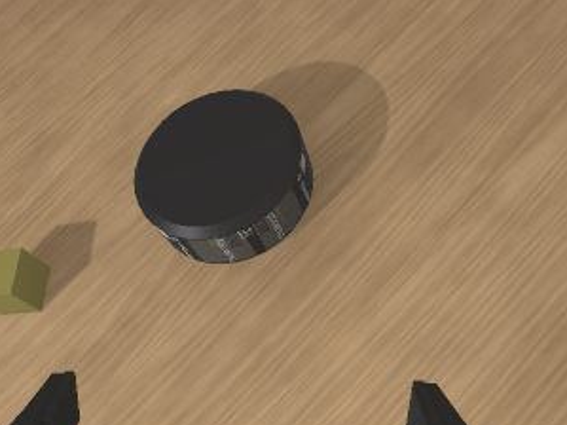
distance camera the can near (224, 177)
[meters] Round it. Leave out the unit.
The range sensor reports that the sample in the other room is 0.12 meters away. 0.26
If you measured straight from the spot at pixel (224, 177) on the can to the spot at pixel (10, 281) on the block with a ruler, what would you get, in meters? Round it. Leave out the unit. 0.12
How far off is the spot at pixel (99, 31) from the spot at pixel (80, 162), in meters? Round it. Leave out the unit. 0.11
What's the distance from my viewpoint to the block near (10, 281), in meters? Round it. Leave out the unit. 0.27
